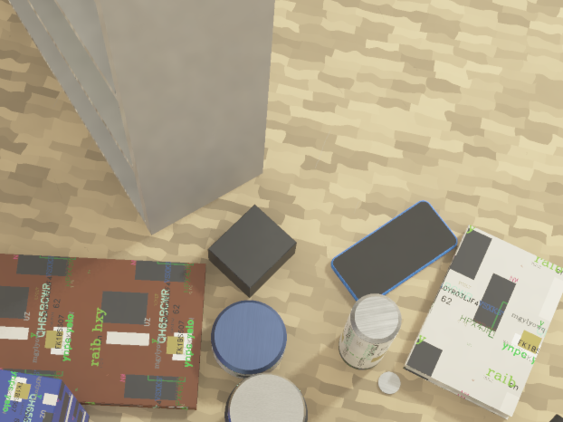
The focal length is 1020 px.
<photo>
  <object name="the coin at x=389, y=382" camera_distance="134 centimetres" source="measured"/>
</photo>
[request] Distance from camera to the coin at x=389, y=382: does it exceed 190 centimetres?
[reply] no
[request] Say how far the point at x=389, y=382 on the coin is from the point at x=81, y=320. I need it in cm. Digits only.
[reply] 41
